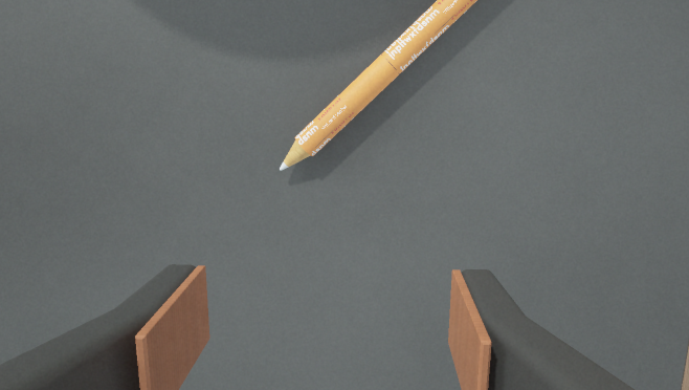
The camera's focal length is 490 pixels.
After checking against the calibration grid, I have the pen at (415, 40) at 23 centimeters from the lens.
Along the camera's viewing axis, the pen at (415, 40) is 23 centimeters out.
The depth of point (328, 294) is 27.4 centimeters.
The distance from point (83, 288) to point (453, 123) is 22.3 centimeters.
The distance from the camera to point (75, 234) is 27.7 centimeters.
